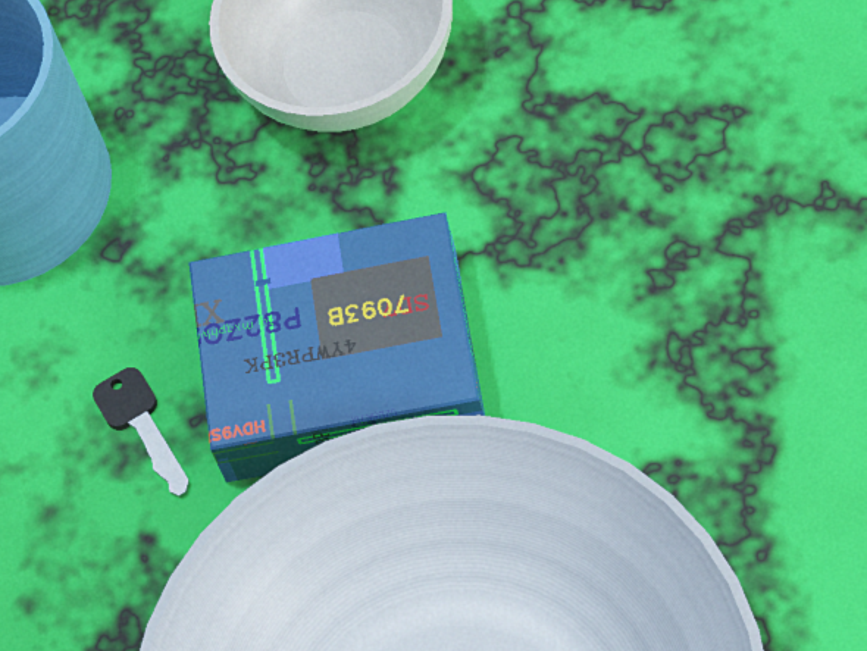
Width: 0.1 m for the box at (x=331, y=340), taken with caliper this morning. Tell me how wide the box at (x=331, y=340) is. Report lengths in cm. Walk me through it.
True span = 10.0 cm (given)
No estimate is needed, so the answer is 10.0 cm.
